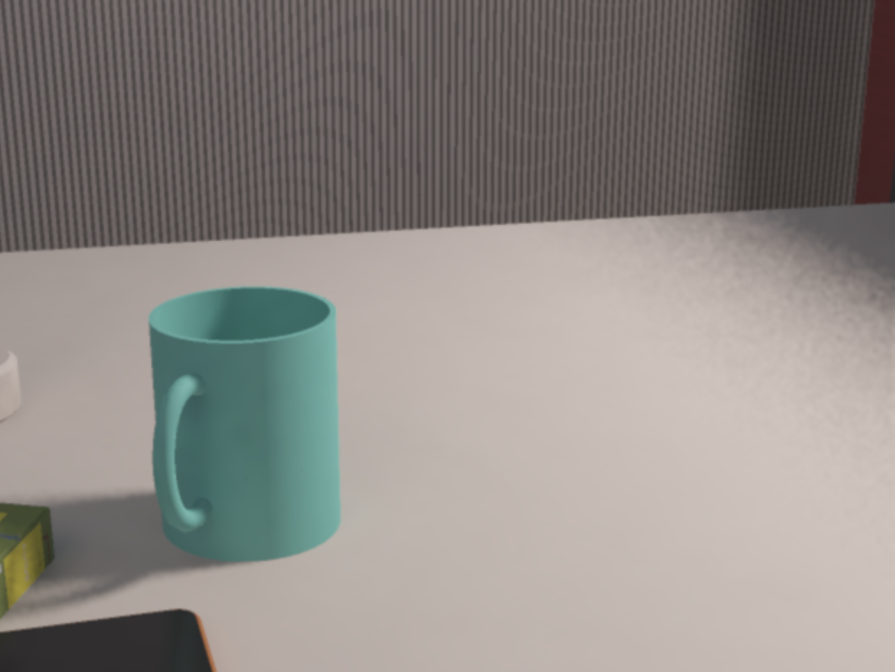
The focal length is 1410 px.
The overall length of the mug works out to 5.6 in.
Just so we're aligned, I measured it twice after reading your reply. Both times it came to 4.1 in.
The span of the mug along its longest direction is 4.1 in.
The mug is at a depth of 18.8 in.
